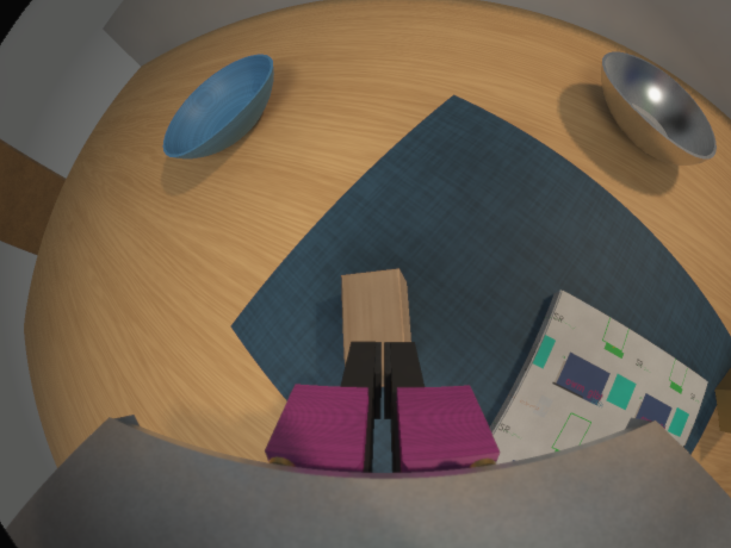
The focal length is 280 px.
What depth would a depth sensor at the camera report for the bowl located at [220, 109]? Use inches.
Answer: around 10.6 inches
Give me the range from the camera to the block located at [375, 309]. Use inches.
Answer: around 5.3 inches
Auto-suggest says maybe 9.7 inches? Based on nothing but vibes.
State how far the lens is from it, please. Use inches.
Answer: around 5.3 inches
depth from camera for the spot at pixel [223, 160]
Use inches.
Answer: around 9.8 inches
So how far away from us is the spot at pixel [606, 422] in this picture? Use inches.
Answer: around 4 inches
